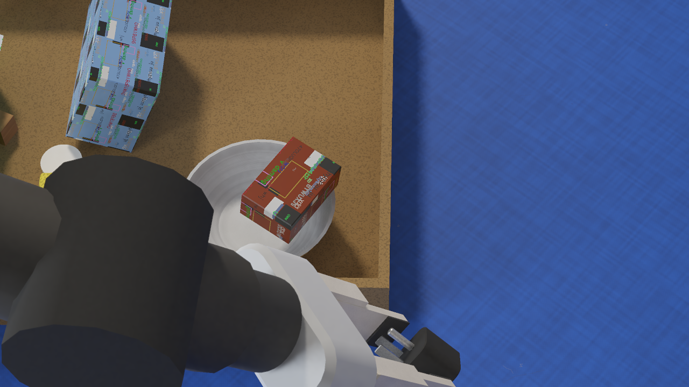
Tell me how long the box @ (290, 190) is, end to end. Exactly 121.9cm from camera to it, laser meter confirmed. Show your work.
Depth = 121.9 cm (given)
Endpoints: (260, 225), (320, 153)
Span in the image = sqrt((320 - 260)^2 + (225 - 153)^2) = 94 px
Focal length: about 1400 px
Actual span = depth * span in the image / focal length = 121.9 * 94 / 1400 = 8.2 cm
